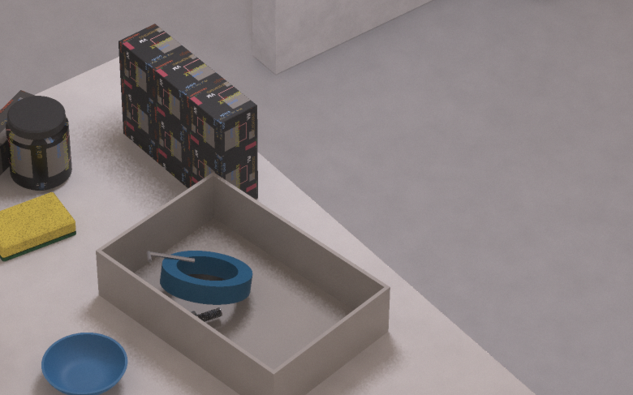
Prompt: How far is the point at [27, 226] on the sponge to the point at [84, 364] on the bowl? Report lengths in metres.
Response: 0.24

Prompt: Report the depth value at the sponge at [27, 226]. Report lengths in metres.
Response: 3.07

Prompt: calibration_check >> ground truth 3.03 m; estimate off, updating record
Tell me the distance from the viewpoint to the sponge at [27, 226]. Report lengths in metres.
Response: 3.03

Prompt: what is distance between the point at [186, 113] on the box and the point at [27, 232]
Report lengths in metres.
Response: 0.24

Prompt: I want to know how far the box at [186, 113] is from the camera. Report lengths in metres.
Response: 3.03

